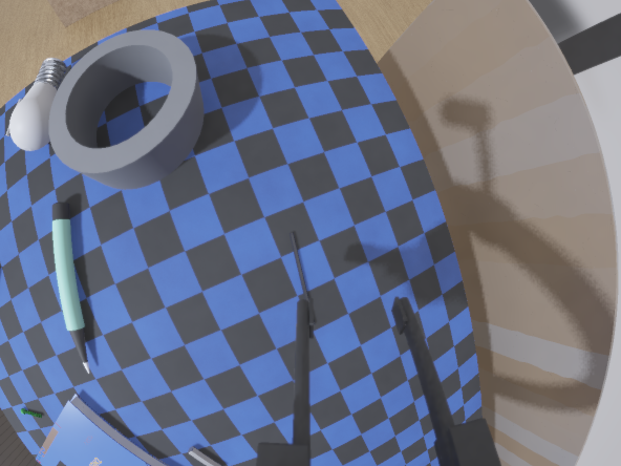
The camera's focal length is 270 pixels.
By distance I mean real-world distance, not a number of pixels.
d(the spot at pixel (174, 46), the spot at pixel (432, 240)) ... 24.8 cm
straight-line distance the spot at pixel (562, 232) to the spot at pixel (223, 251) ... 41 cm
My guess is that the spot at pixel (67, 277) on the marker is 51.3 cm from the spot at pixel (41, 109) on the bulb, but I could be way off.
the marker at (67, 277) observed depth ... 13.4 cm
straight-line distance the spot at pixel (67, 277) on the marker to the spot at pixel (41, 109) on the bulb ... 12.6 cm
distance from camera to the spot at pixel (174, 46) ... 12.8 cm
